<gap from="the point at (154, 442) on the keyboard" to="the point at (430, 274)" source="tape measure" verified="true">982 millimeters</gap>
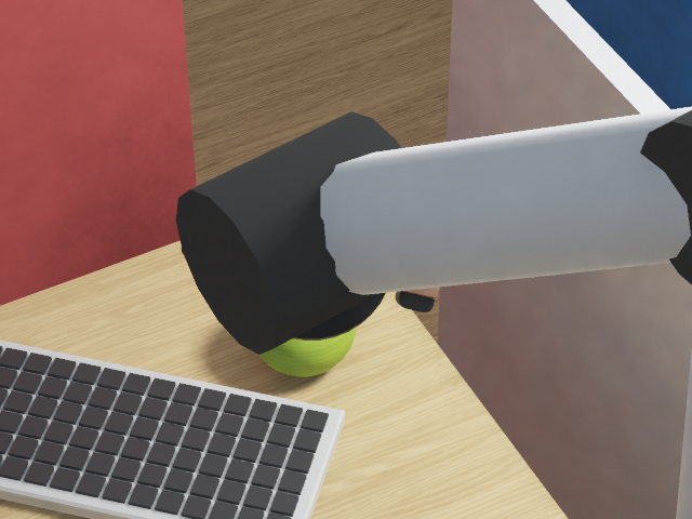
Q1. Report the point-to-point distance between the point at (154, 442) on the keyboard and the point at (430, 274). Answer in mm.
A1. 982

